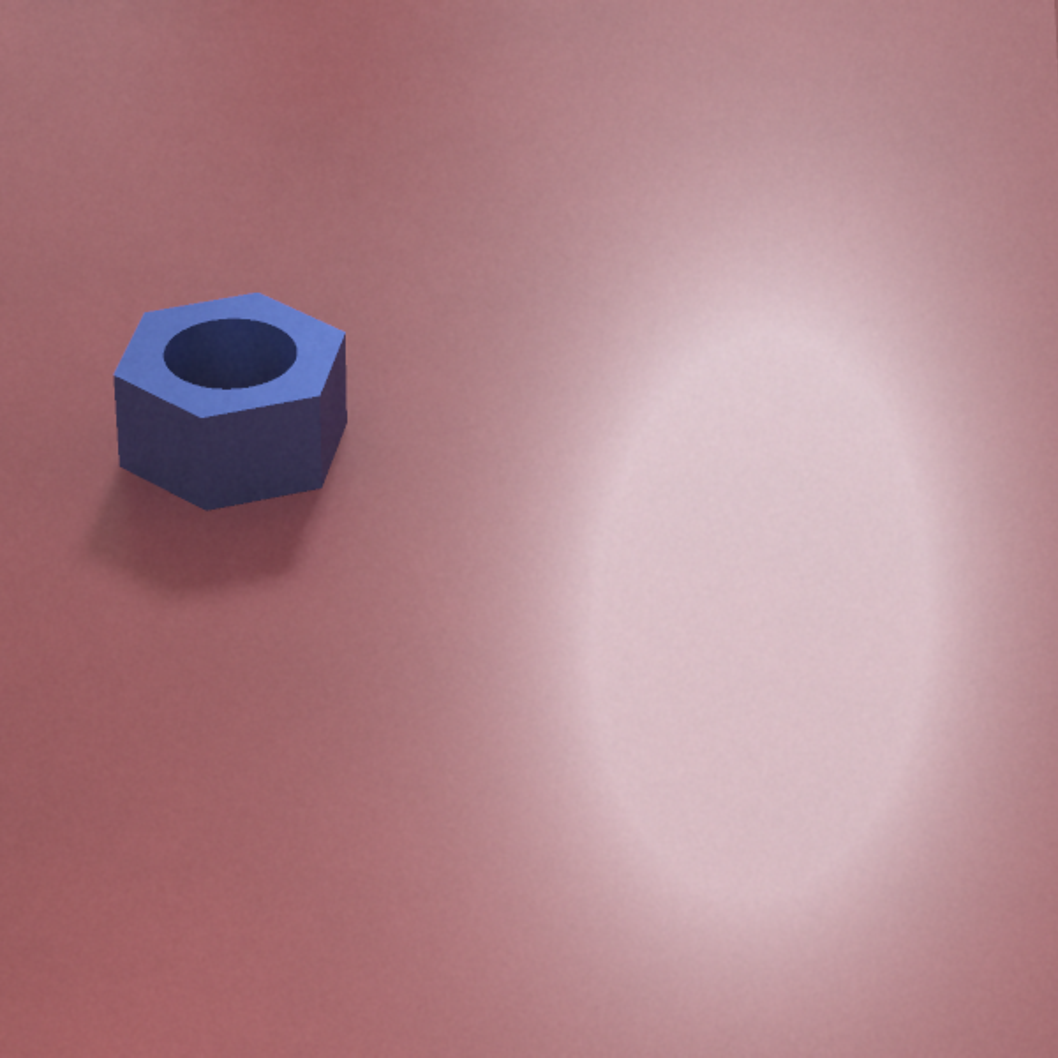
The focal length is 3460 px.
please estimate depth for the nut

Roughly 24.5 in.

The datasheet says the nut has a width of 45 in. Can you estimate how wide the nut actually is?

That 45 in doesn't fit this picture. I'd estimate 1.7 in.

